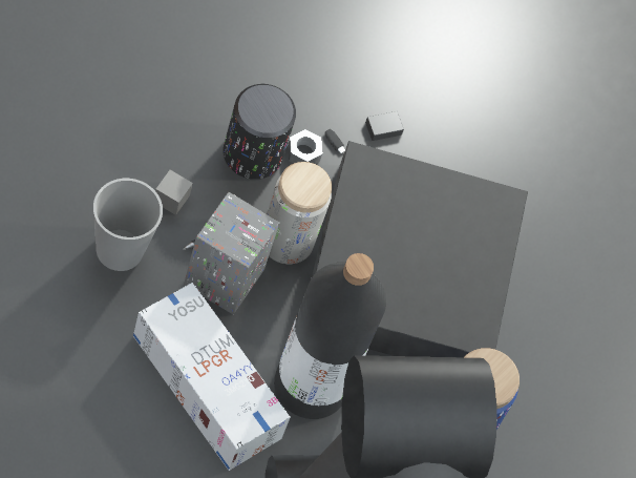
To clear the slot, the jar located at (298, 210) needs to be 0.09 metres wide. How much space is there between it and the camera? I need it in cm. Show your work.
Physical span ≈ 6.3 cm
Edges: (270, 204), (322, 221)
Span in the image = √((322 - 270)² + (221 - 204)²) = 55 px
Focal length ≈ 2310 px
Distance = focal length · physical span / span in the image = 2310 · 6.3 / 55 = 264.6 cm
